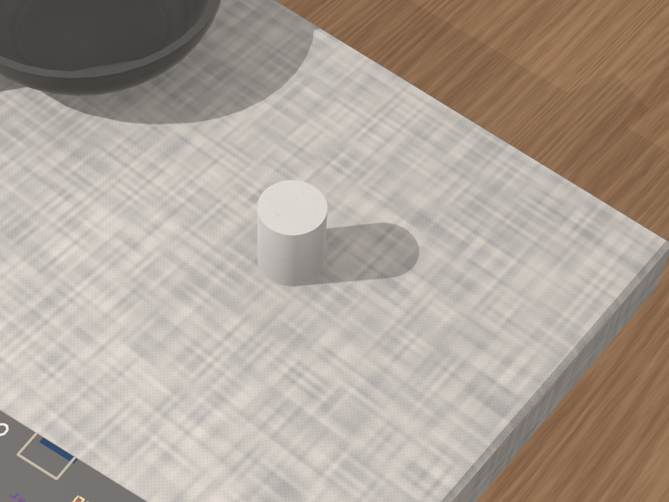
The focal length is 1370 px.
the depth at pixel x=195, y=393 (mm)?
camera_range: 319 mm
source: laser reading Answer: 319 mm.
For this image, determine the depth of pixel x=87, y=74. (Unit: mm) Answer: That's 347 mm.
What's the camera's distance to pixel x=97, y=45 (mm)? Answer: The camera is 380 mm from pixel x=97, y=45.
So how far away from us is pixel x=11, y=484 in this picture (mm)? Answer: The camera is 303 mm from pixel x=11, y=484.
